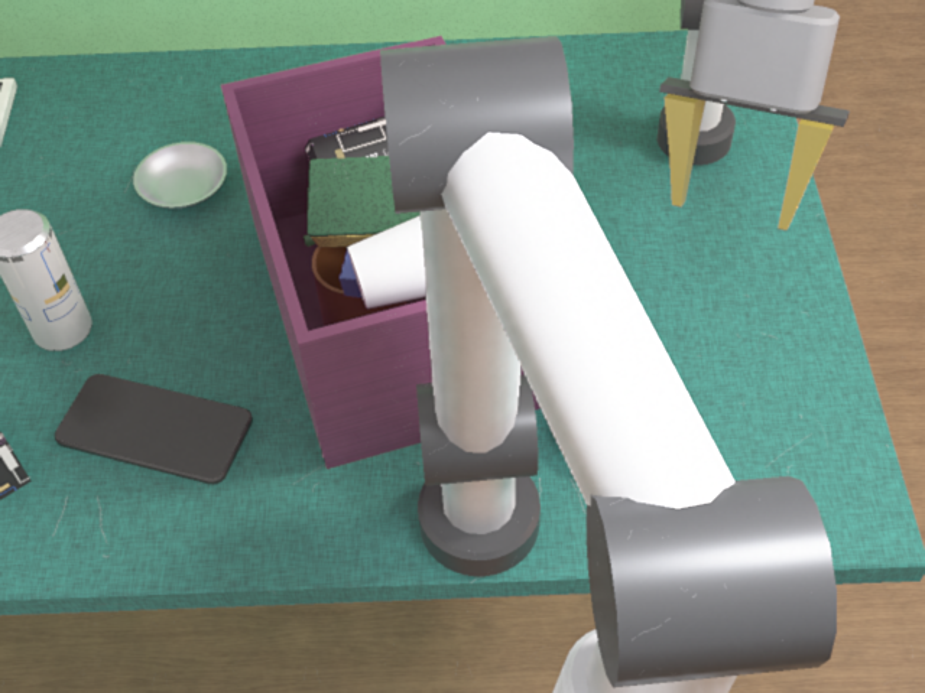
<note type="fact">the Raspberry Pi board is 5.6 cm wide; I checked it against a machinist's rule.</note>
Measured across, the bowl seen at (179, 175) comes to 9 cm.
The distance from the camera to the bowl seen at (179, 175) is 118.8 cm.
